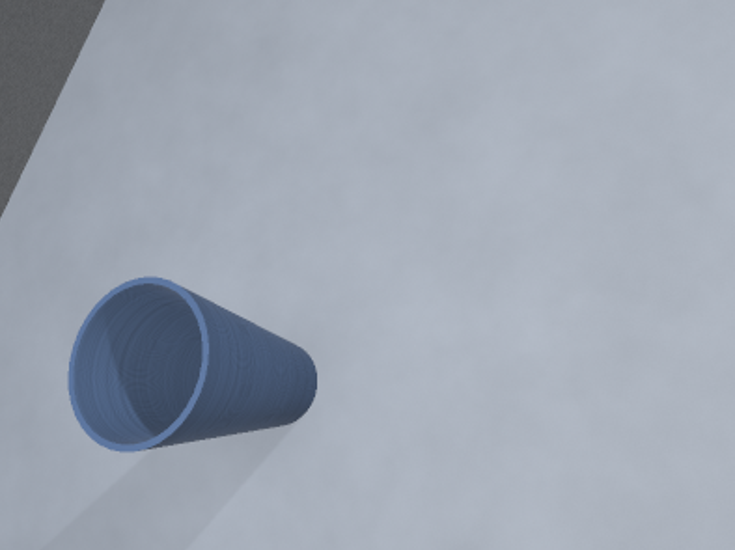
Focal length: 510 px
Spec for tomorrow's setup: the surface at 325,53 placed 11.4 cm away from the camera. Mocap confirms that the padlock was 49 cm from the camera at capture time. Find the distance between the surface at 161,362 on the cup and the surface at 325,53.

23.9 cm

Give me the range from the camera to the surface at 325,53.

38.2 cm

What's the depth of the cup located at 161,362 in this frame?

27.8 cm

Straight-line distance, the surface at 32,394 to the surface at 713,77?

49.5 cm

